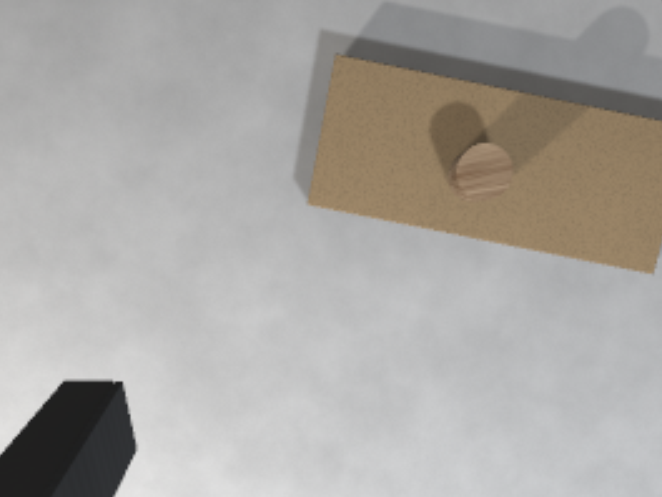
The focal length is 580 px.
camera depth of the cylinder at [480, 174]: 367 mm
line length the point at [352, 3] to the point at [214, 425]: 331 mm
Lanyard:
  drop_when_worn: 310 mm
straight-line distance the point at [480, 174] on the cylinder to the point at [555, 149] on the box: 72 mm
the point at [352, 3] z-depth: 428 mm
